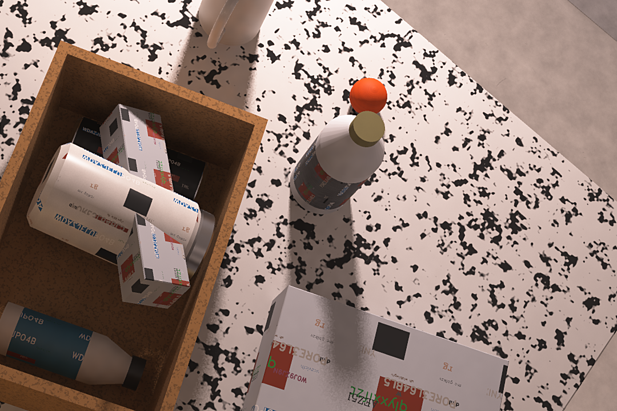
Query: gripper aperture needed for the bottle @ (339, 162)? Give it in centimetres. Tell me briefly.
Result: 6.1 centimetres wide.
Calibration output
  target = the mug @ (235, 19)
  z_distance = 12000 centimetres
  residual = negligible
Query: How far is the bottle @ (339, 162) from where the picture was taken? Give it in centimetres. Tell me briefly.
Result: The bottle @ (339, 162) sits about 98.9 centimetres away.
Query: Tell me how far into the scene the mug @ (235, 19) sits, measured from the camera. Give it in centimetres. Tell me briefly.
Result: Roughly 108.3 centimetres. The 12000 centimetres figure must have the wrong number or unit.
